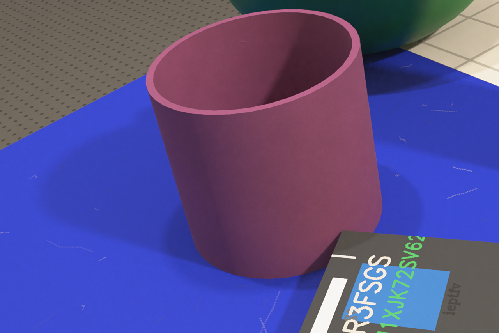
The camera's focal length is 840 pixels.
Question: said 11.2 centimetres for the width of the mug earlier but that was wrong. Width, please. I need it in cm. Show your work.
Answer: Distance from the camera ≈ 33.8 cm
Endpoints: (173, 174), (370, 115)
Size in pixels = √((370 - 173)² + (174 - 115)²) = 206 px
True size = distance from the camera × size in pixels / focal length = 33.8 × 206 / 840 = 8.3 cm
